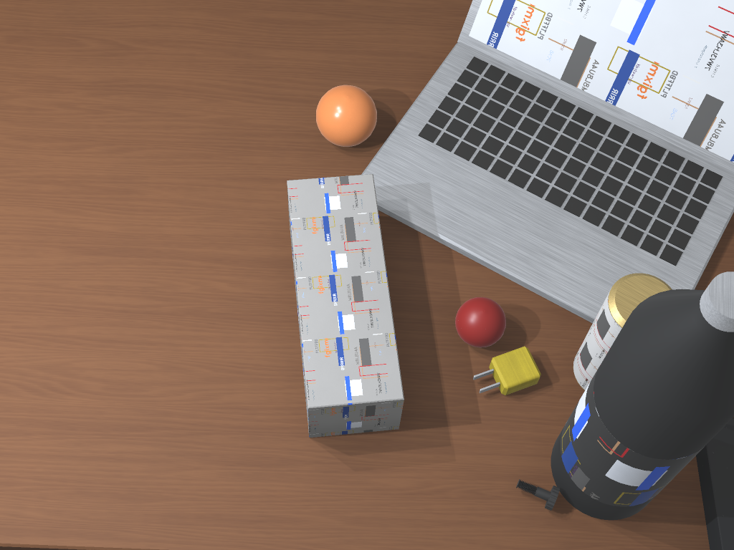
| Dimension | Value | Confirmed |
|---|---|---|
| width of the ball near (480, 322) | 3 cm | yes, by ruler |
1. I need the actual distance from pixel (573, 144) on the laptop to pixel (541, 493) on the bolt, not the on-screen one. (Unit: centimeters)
24.5 cm
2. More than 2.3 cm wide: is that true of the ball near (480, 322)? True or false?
true
